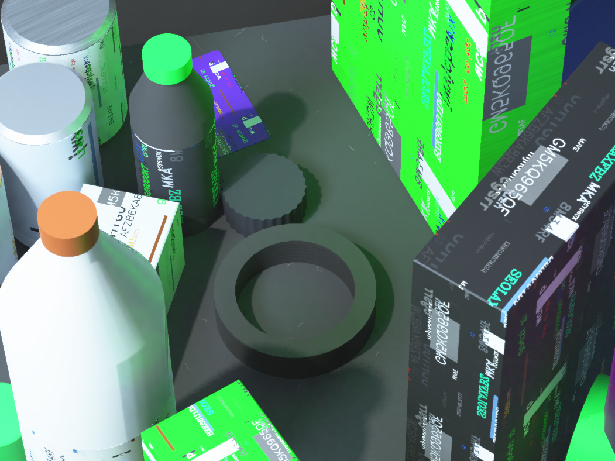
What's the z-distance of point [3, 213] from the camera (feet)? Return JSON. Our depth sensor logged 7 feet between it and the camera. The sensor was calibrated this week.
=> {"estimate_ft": 7}
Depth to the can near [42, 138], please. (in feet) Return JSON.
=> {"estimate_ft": 6.9}
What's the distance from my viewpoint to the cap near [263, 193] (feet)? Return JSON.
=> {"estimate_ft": 7.4}
